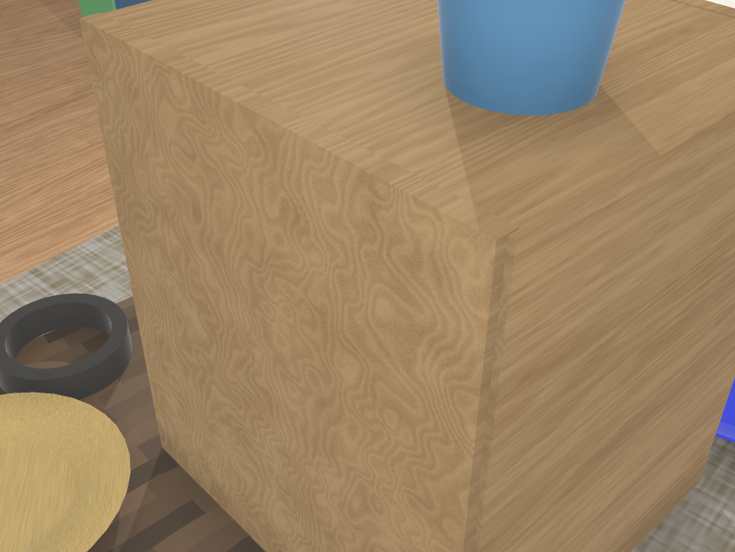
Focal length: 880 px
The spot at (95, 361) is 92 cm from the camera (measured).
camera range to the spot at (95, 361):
92 cm
